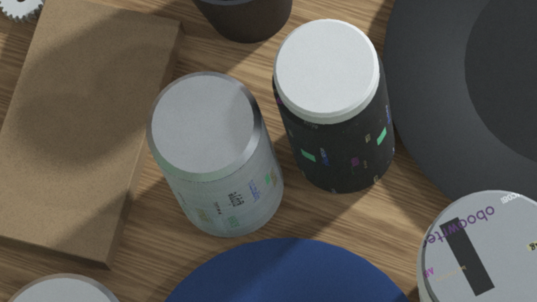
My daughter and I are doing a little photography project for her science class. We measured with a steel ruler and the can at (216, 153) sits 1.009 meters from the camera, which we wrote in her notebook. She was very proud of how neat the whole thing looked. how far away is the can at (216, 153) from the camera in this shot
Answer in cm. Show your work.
Distance from the camera ≈ 100.9 cm (your figure)
There's nothing to calculate: the depth is 100.9 cm.
